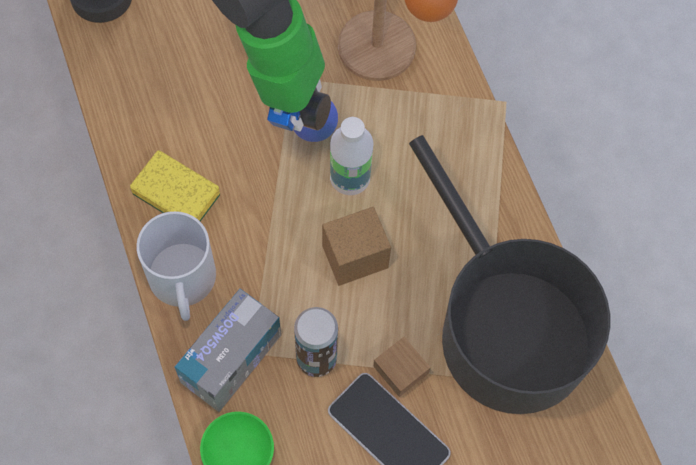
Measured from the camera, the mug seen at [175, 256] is 1.7 m away.
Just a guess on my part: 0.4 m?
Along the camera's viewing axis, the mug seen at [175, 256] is 1.7 m out.
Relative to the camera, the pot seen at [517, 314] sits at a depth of 1.6 m.
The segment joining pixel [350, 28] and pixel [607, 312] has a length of 0.6 m.
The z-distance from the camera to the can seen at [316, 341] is 1.5 m.
